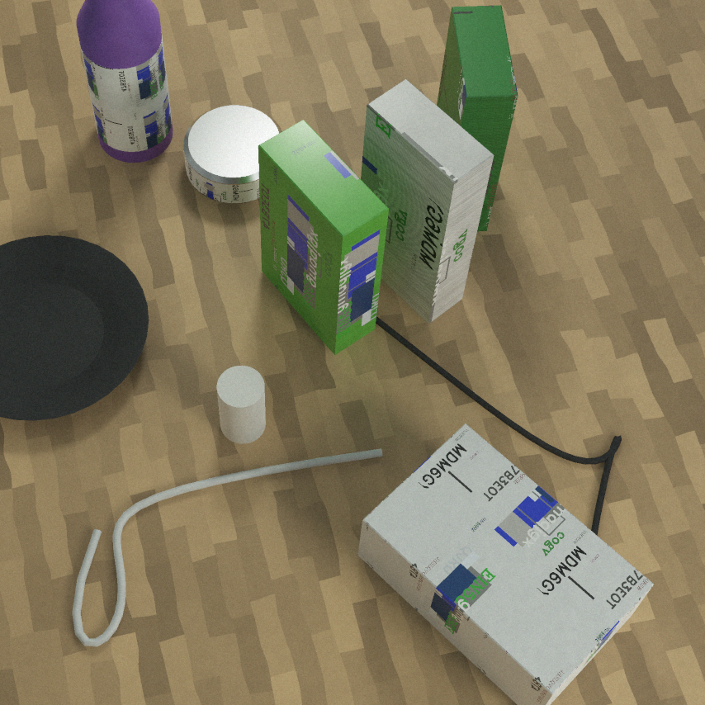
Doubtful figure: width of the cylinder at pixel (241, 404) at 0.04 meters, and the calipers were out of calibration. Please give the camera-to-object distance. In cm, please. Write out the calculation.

Actual size ≈ 3.3 cm
Endpoints: (219, 405), (264, 404)
Apparent size = √((264 - 219)² + (405 - 404)²) = 45 px
Focal length ≈ 1290 px
Depth = focal length · actual size / apparent size = 1290 · 3.3 / 45 = 94.6 cm
